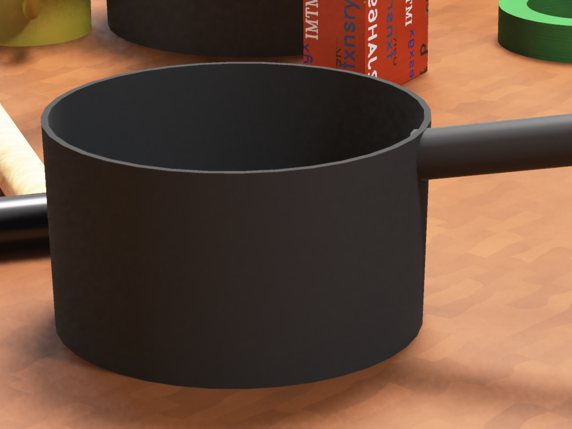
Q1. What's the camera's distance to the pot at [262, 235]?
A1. 0.935 m

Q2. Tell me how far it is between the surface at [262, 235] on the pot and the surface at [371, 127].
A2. 0.145 m

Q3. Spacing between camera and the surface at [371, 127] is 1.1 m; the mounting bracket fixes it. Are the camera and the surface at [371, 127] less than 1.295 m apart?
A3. yes

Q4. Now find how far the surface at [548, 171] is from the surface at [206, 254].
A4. 0.355 m

